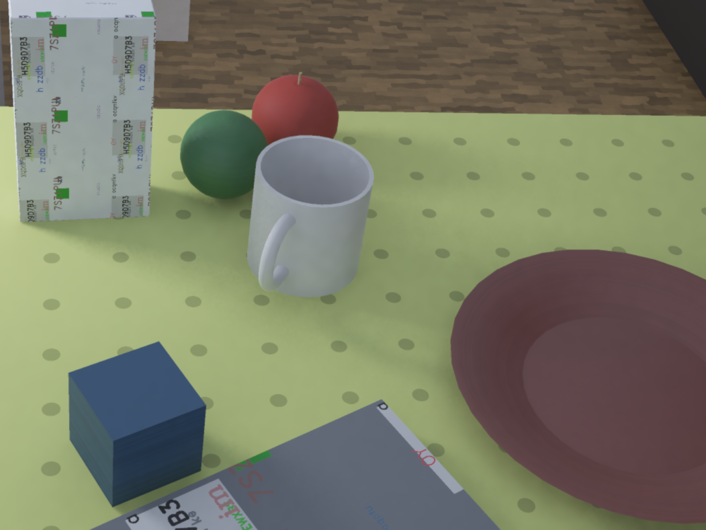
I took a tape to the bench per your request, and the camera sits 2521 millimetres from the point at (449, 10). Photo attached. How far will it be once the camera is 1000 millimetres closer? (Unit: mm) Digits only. 1521
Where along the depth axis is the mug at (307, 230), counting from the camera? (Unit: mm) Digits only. 730
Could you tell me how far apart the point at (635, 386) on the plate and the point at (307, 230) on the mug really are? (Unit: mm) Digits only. 208
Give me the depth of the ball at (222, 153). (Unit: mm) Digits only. 784
